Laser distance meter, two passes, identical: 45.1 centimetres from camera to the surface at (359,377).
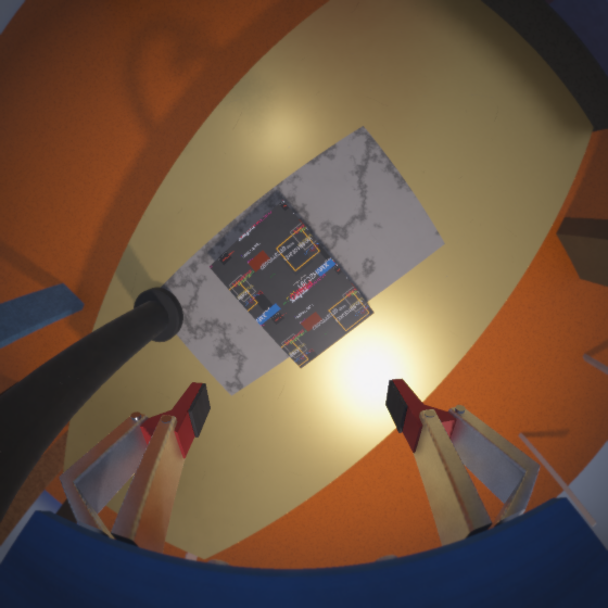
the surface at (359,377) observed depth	45.1 centimetres
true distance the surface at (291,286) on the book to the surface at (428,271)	21.3 centimetres
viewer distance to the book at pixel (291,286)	38.4 centimetres
